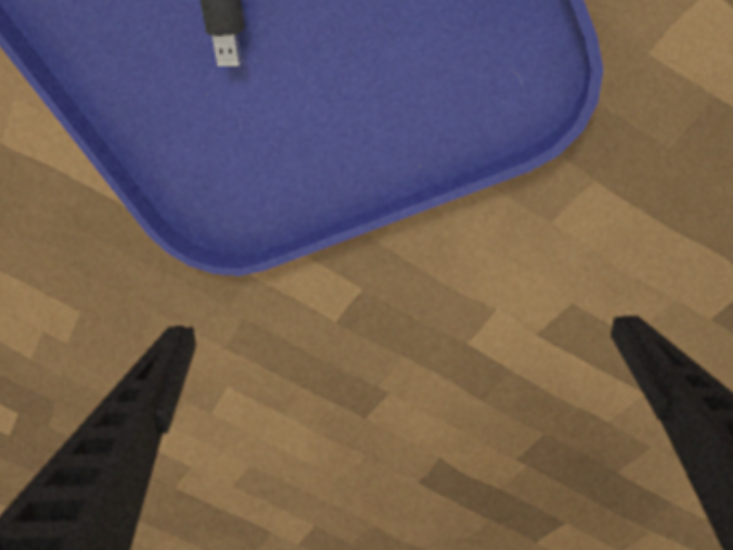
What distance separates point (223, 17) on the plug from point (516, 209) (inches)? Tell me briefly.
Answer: Just about 5.4 inches.
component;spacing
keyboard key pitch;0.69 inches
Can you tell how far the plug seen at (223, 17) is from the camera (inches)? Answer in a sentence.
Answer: It's 9.1 inches away.
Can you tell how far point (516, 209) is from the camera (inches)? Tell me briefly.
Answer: 10.9 inches from the camera.
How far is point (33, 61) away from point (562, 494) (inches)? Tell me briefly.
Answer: Around 13.1 inches, point to point.
